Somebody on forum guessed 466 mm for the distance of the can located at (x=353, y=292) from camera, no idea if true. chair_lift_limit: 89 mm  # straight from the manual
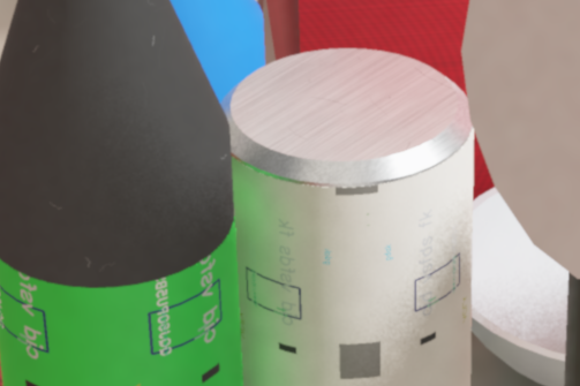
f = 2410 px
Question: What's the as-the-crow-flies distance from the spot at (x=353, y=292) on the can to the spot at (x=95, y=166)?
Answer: 91 mm.

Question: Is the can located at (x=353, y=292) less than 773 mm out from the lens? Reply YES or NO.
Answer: YES.

